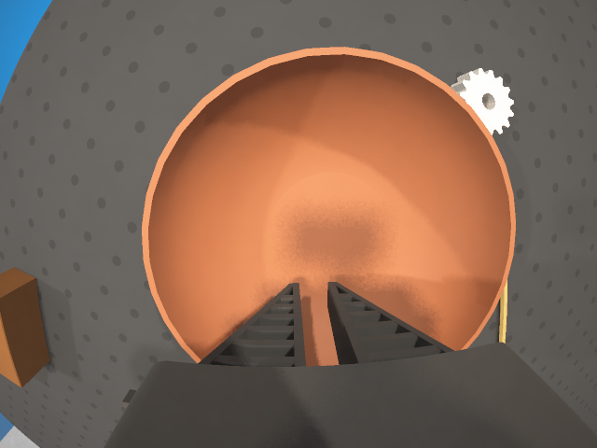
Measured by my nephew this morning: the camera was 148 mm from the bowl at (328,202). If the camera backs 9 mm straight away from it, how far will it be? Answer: That would be 157 mm.
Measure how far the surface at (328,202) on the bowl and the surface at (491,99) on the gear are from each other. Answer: I get 105 mm.
